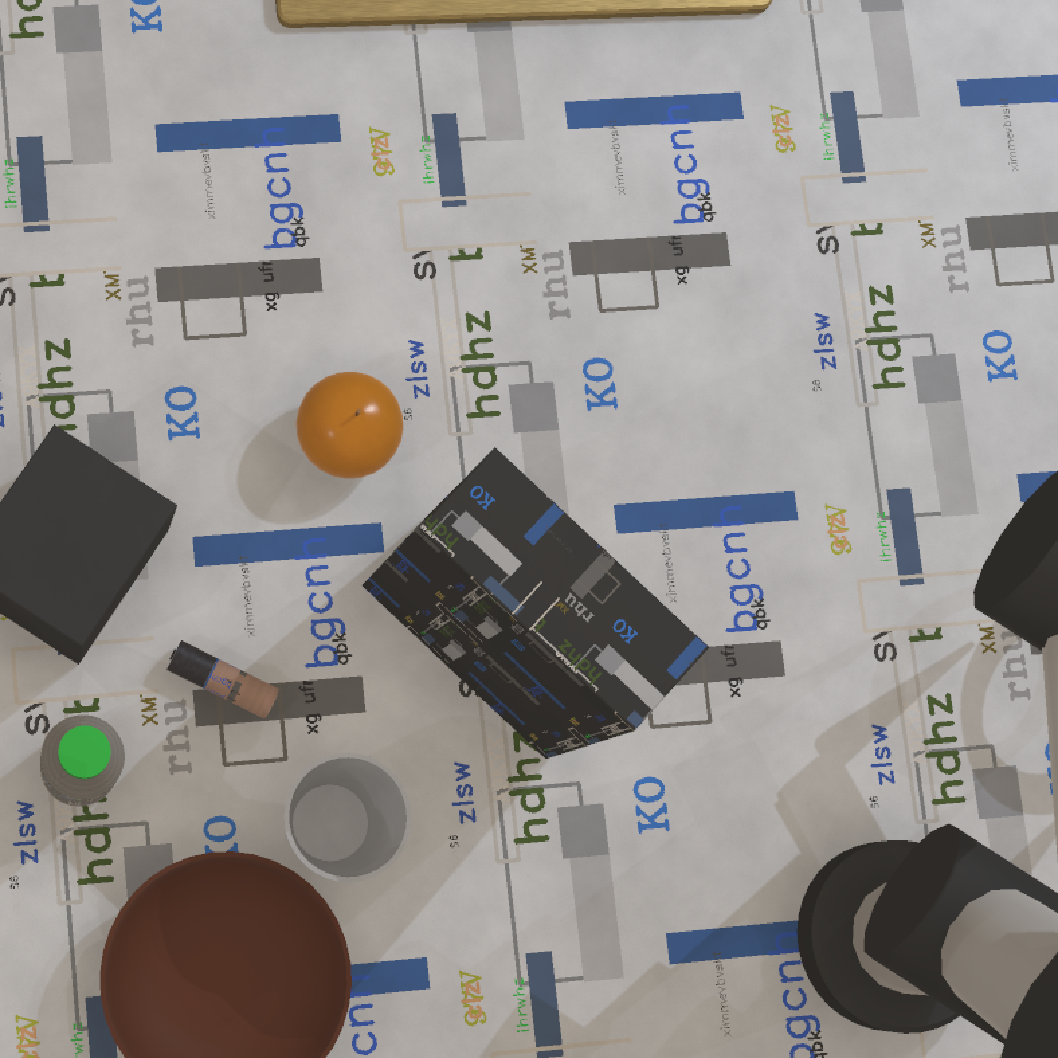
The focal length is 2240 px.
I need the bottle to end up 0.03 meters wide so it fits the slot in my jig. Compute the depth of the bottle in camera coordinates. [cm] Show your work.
Real span ≈ 4.9 cm
Edge pixels: (40, 759), (124, 759)
Apparent span = 124 − 40 = 84 px
Depth = focal length × real span / apparent span = 2240 × 4.9 / 84 = 130.7 cm
